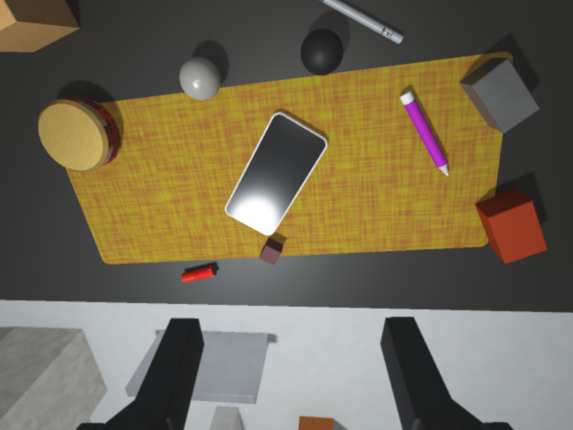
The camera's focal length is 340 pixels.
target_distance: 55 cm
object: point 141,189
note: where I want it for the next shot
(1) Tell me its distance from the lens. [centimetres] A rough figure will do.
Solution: 45 cm
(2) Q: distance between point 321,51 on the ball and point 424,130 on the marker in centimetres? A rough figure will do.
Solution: 14 cm
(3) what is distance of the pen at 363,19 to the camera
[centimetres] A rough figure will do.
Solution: 34 cm
